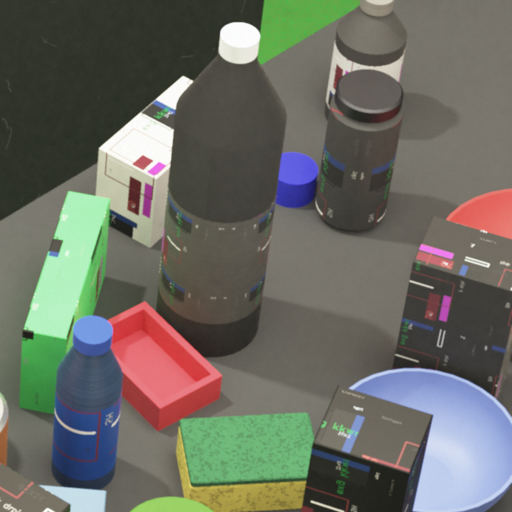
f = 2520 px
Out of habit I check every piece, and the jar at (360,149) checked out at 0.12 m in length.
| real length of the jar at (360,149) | 0.12 m |
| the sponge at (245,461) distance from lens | 1.61 m |
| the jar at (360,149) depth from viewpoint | 1.76 m |
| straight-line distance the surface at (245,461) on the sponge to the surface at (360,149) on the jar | 0.27 m |
